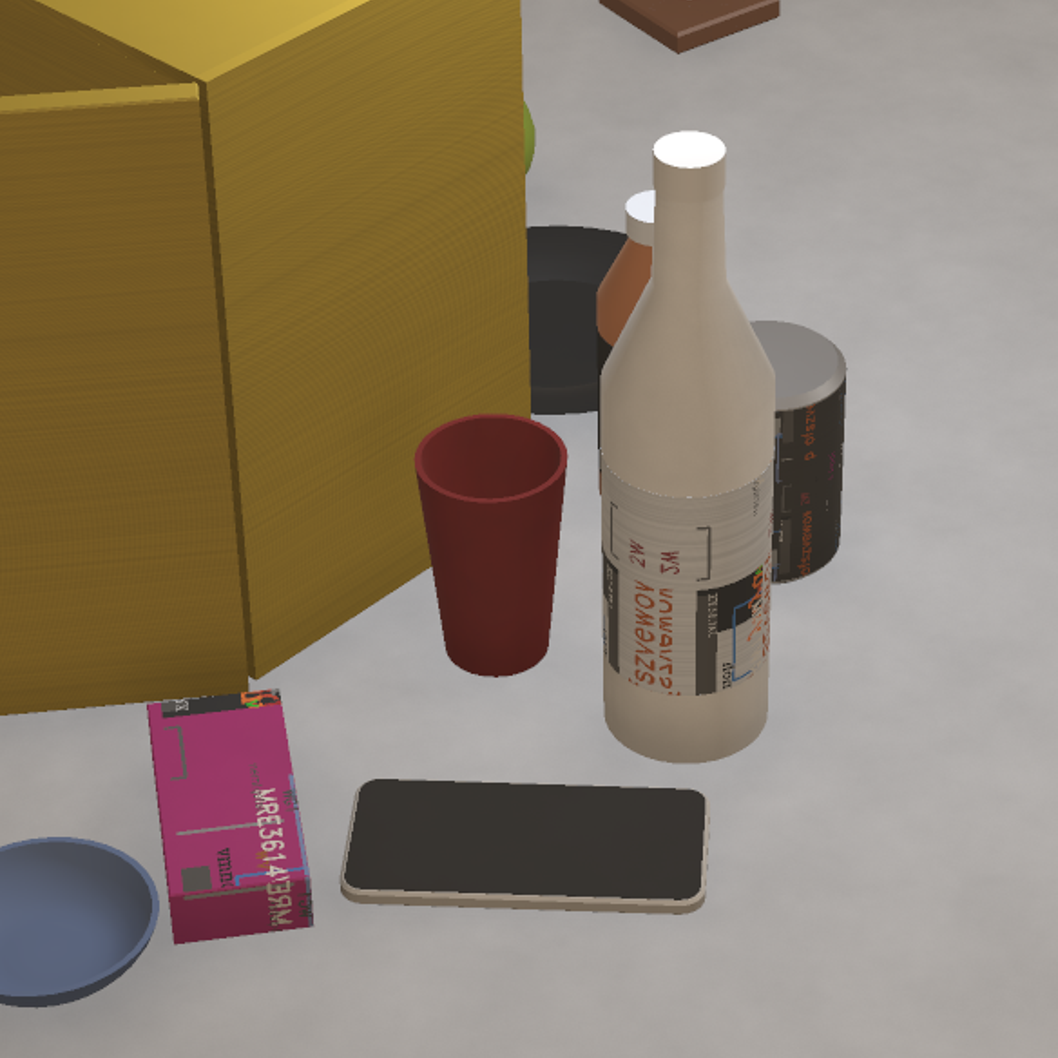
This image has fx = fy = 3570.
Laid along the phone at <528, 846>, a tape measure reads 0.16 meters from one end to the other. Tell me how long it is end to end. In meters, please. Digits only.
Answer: 0.16
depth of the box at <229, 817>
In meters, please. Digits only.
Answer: 1.56
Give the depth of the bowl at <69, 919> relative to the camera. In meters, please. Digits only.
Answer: 1.54
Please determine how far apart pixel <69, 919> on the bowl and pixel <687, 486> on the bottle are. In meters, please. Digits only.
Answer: 0.33
